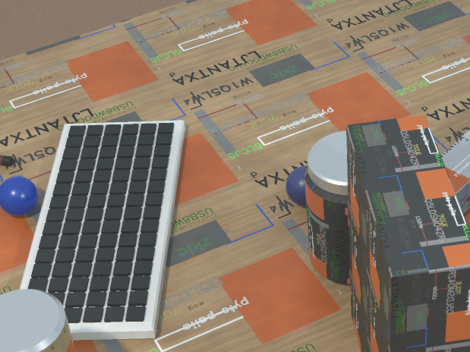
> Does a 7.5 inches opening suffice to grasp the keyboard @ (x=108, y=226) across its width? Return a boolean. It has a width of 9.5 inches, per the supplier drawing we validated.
False
